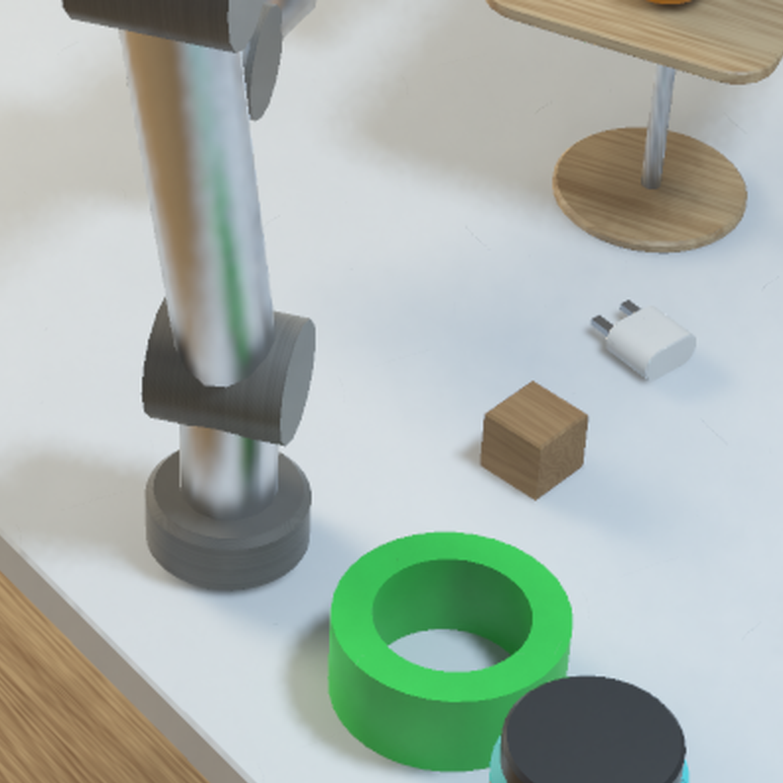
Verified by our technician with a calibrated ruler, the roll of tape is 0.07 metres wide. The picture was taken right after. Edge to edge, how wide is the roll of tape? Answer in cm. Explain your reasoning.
Physical size = 7.0 cm (given)
No estimate is needed, so the answer is 7.0 cm.
